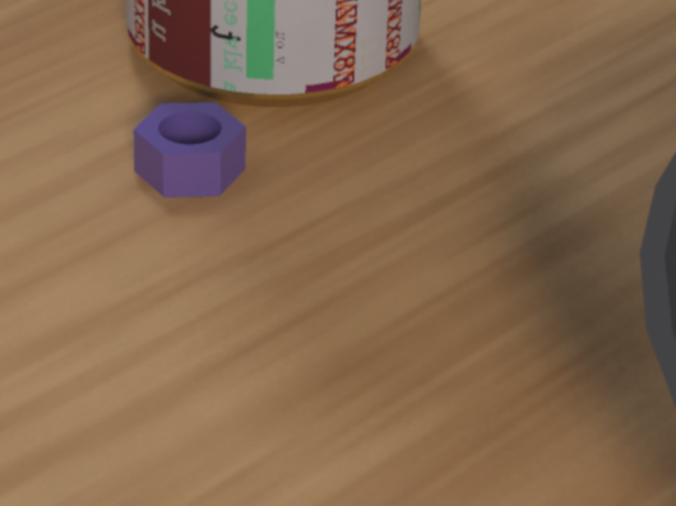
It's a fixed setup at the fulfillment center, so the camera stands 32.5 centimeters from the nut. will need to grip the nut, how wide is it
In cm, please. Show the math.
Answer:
Distance = 32.5 cm (as stated)
Opposite edges: (134, 149), (245, 149)
Size in pixels = 245 - 134 = 111 px
Focal length ≈ 2270 px
Actual size = distance * size in pixels / focal length = 32.5 * 111 / 2270 = 1.6 cm
